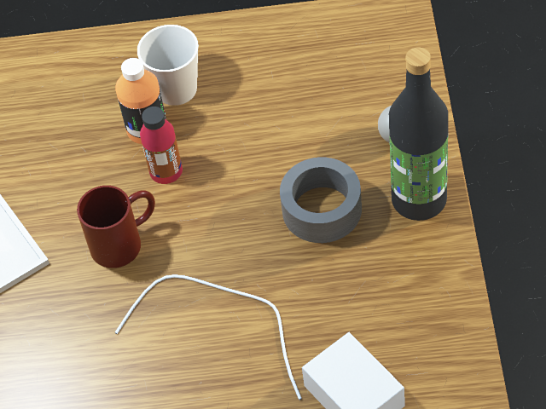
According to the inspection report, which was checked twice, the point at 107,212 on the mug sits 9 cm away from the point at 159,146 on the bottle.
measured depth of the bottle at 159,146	166 cm
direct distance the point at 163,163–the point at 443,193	30 cm
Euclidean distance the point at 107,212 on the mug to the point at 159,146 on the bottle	9 cm
